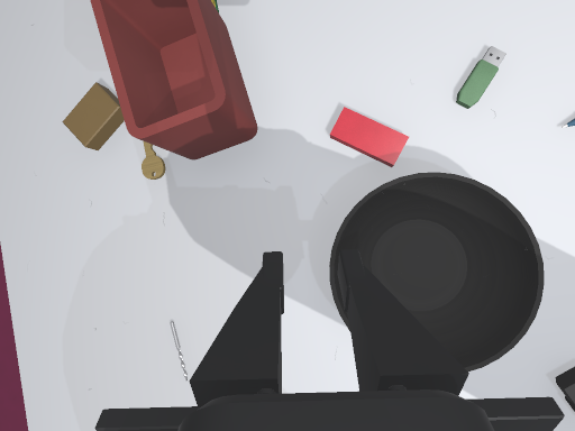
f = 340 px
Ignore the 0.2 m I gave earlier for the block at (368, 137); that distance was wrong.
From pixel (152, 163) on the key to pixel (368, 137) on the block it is 0.178 m.
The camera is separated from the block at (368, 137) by 0.247 m.
